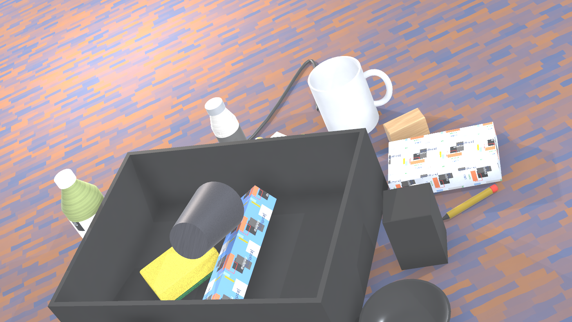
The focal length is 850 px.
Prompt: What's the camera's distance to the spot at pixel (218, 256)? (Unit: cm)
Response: 122.5 centimeters

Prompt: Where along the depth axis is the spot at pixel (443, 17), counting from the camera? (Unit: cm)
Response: 152.6 centimeters

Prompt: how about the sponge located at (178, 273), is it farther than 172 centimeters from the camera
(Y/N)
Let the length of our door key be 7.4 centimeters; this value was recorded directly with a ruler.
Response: N

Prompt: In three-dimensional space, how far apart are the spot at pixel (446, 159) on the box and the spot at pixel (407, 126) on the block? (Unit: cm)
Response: 10.7 centimeters

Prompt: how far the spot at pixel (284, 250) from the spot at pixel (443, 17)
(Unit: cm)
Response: 56.3 centimeters

